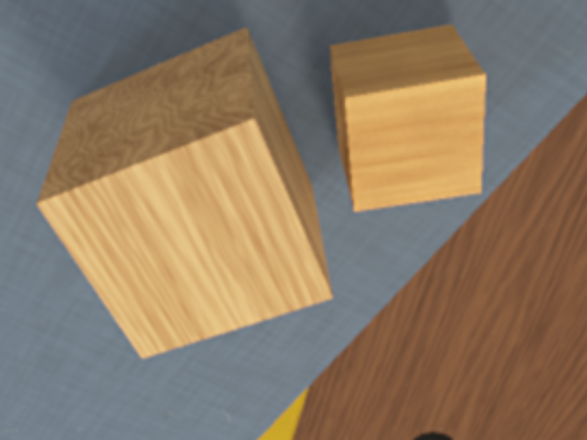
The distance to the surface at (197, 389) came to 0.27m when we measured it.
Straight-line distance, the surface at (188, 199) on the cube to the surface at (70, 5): 0.06m.
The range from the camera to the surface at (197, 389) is 0.27m.
